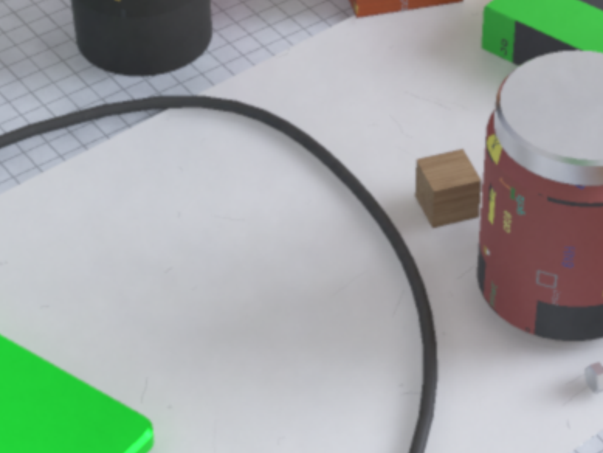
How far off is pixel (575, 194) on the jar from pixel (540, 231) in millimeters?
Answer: 28 mm
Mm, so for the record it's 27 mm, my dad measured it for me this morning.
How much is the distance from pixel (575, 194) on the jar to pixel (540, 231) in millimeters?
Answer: 27 mm
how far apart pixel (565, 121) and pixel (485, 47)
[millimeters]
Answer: 218 mm
